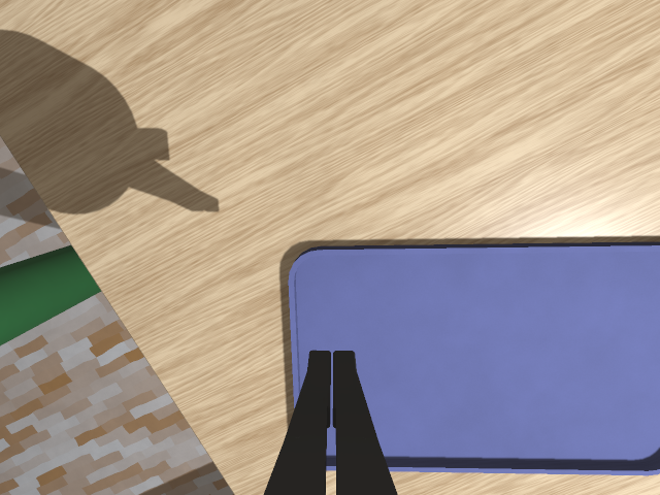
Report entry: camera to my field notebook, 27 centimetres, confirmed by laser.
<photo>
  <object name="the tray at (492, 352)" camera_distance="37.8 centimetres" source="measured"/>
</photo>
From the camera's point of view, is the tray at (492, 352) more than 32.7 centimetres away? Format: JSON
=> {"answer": true}
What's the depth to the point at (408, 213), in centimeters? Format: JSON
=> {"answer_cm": 36}
